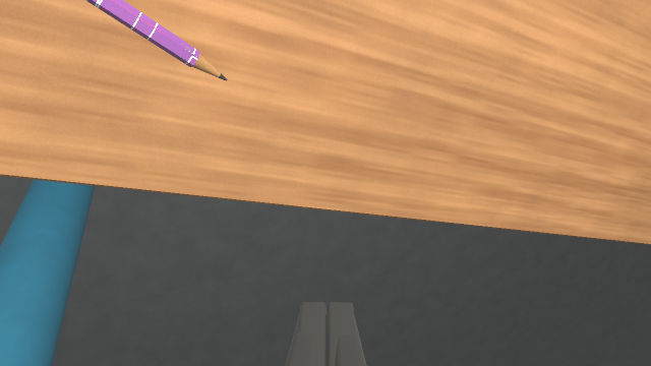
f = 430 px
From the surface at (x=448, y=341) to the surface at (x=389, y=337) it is 31 centimetres.
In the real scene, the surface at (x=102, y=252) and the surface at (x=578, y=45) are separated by 110 centimetres, point to point.
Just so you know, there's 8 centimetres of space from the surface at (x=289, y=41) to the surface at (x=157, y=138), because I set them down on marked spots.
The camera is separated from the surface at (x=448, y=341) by 187 centimetres.
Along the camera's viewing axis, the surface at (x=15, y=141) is 19 centimetres out.
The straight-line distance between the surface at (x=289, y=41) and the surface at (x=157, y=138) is 8 centimetres.
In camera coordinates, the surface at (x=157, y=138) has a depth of 21 centimetres.
